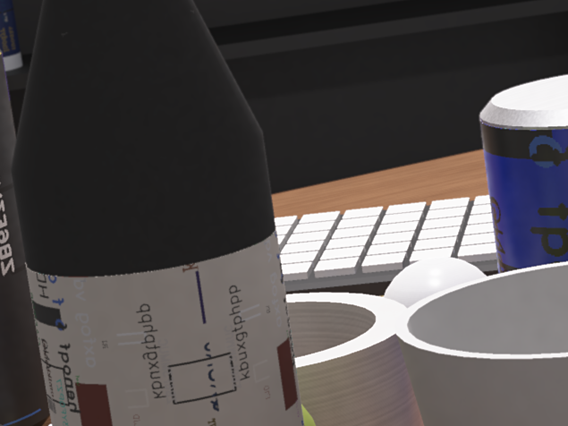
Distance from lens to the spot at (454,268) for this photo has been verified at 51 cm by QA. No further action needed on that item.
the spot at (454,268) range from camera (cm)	51
